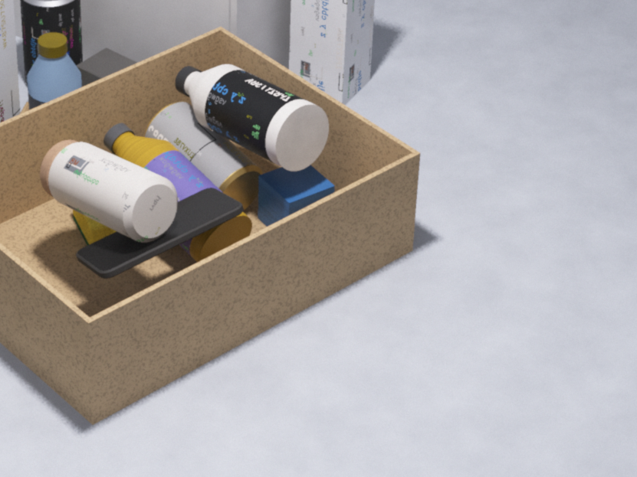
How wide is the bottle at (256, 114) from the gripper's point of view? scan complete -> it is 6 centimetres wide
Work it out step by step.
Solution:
Physical size ~ 6.0 cm (your figure)
Answer: 6.0 cm
